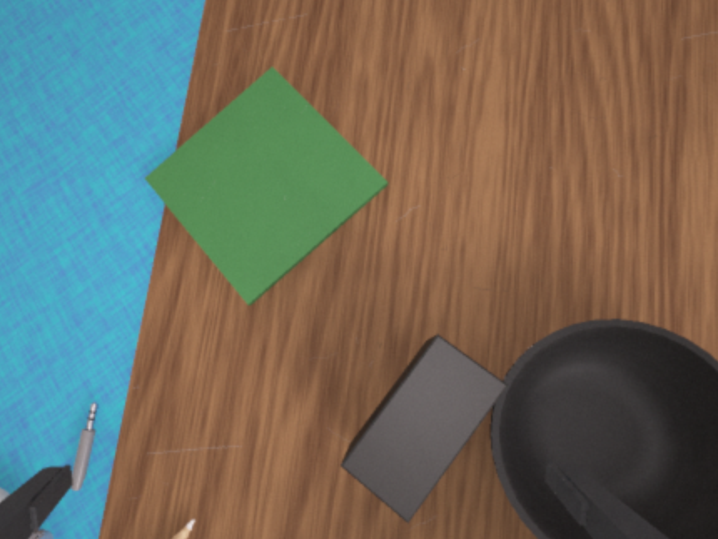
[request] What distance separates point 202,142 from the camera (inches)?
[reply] 10.2
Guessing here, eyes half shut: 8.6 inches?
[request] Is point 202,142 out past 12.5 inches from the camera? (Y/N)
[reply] N
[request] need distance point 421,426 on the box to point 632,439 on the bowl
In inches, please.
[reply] 4.2
